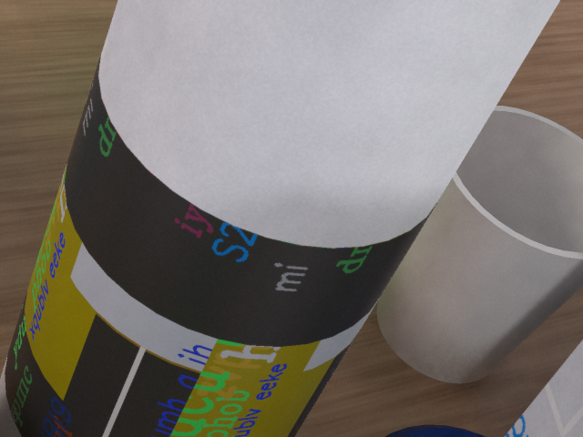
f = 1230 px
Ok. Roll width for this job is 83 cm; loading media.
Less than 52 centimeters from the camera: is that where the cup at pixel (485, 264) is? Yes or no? Yes.
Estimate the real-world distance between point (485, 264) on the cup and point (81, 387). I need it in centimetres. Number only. 16.3
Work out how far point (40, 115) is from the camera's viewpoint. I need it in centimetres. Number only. 49.8
